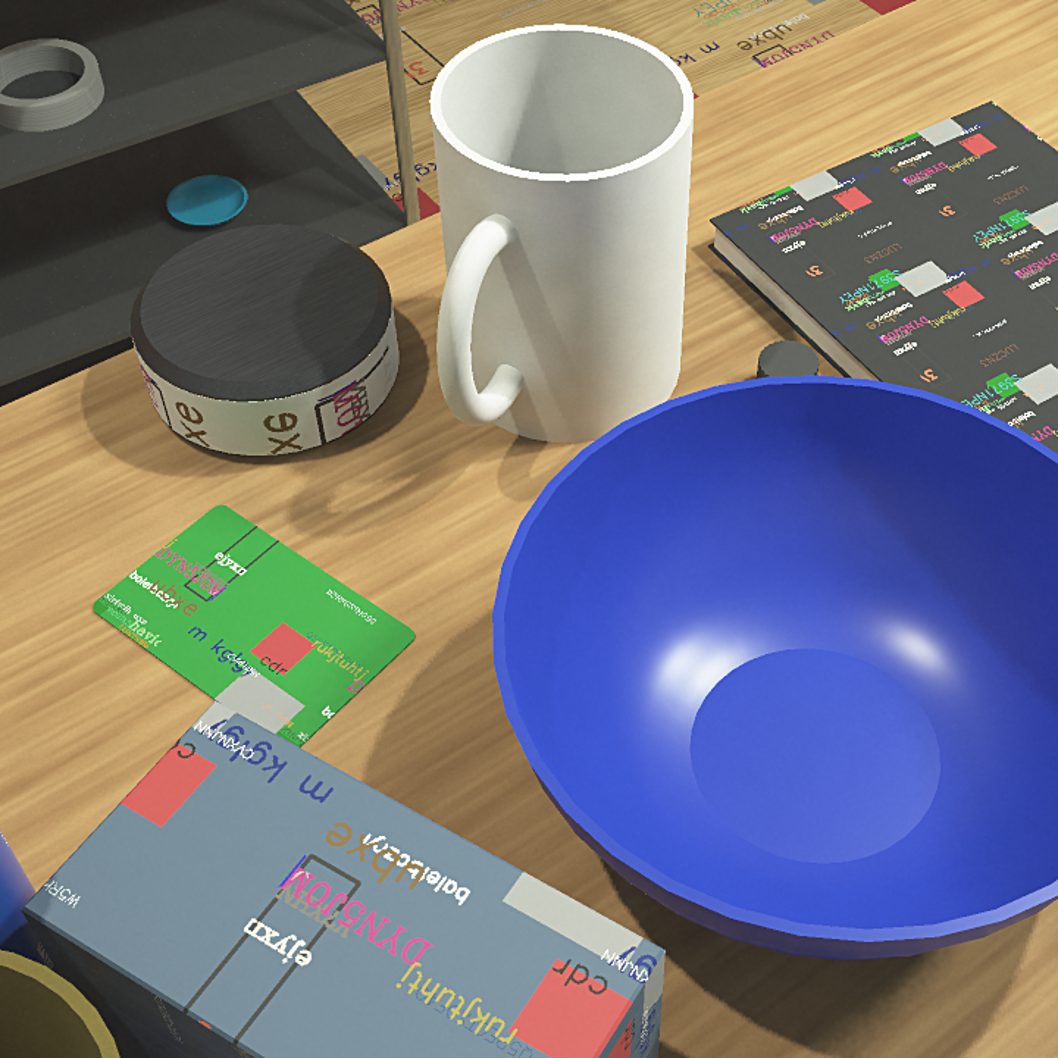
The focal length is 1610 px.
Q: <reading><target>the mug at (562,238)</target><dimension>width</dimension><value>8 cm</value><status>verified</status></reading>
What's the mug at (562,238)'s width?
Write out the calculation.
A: Real size = 8.0 cm (as stated)
Answer: 8.0 cm
